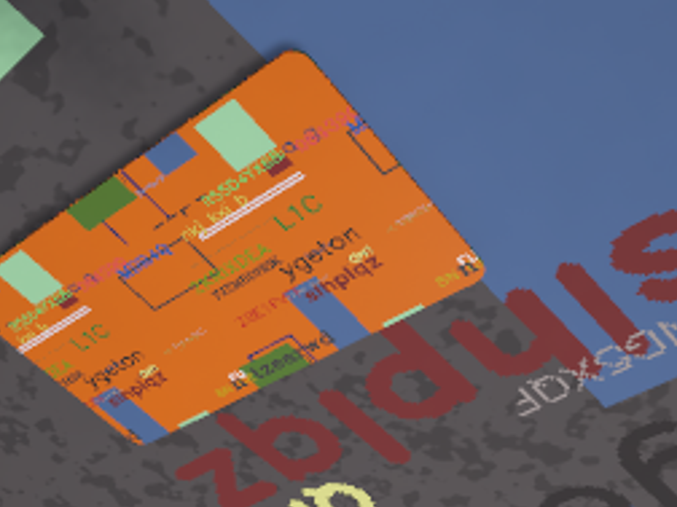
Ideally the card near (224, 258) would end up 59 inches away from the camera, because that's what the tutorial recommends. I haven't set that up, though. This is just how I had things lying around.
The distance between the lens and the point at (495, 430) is 7 inches.
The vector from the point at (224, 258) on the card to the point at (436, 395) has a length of 2 inches.
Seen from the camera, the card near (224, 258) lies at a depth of 6 inches.
